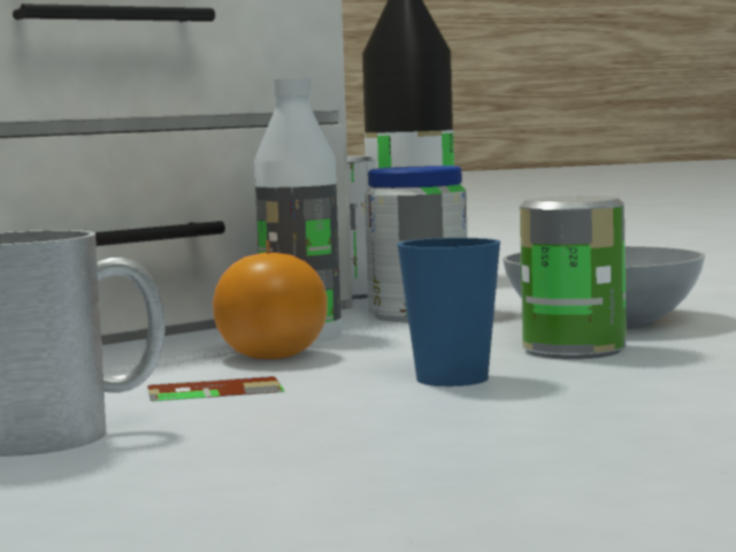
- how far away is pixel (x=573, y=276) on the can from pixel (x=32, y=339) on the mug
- 0.391 m
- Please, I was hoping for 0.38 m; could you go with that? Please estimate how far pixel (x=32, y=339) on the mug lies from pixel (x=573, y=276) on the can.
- 0.391 m
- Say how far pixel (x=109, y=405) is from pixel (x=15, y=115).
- 0.274 m
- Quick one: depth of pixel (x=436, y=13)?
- 3.745 m
